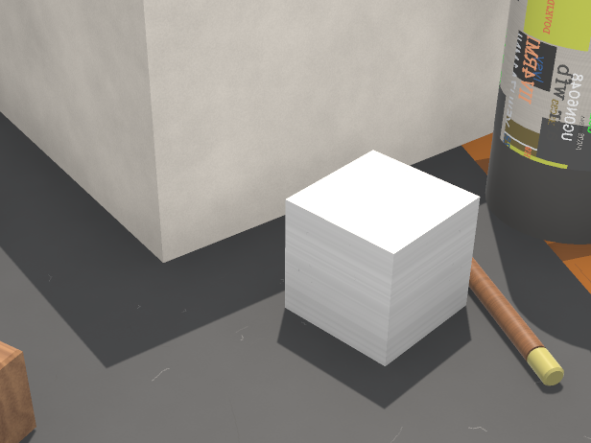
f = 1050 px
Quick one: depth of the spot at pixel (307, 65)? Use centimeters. Somewhere near 48.3 centimeters.
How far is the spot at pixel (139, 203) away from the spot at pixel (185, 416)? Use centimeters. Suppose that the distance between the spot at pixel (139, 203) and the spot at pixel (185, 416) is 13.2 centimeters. It comes to 13.2 centimeters.
